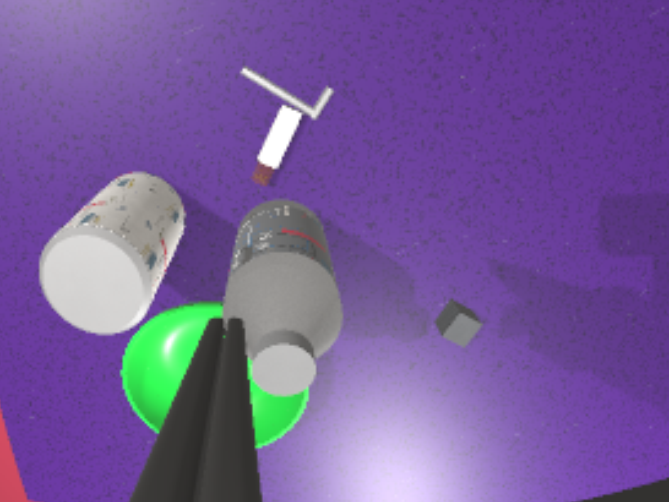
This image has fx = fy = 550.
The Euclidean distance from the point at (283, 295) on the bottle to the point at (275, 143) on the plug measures 130 millimetres.
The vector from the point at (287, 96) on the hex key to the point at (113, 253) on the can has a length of 163 millimetres.
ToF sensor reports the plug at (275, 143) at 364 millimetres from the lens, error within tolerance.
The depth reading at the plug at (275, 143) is 364 millimetres.
